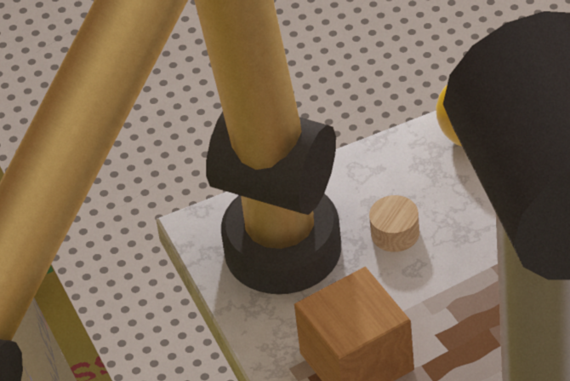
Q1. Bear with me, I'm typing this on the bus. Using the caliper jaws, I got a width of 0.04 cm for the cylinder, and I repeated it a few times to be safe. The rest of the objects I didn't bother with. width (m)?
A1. Roughly 0.04 meters. The 0.04 cm figure must have the wrong number or unit.

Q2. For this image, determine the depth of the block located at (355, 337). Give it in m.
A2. I'd estimate 2.01 meters.

